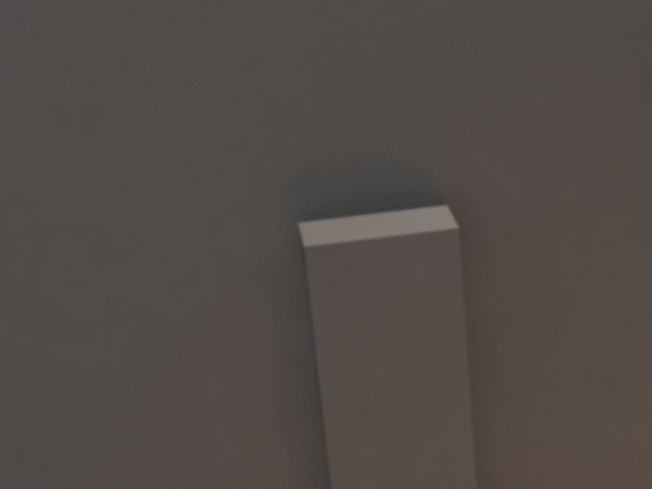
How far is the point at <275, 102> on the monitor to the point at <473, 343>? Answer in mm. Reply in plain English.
Just about 122 mm.
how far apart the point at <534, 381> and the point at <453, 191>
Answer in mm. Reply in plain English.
roughly 86 mm
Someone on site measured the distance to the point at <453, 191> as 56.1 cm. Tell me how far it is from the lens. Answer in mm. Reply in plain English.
No need to estimate: it's 561 mm.
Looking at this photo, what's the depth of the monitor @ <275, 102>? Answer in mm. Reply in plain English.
543 mm from the camera.
